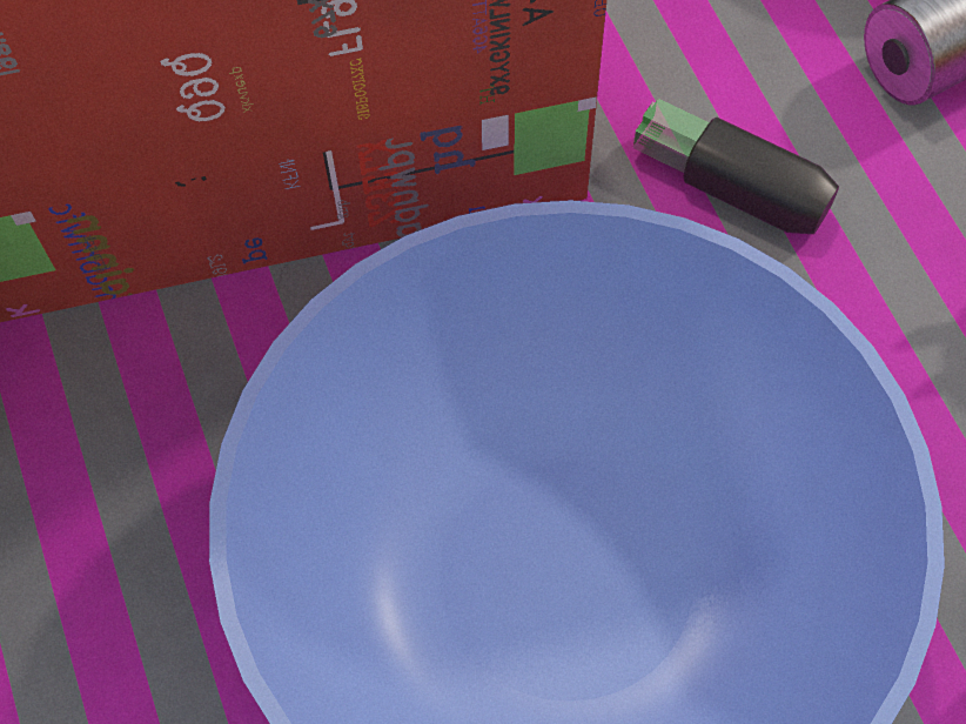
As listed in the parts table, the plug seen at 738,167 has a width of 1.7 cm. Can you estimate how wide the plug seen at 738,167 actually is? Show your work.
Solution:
Actual size = 1.7 cm (from the question)
So the width is 1.7 cm.
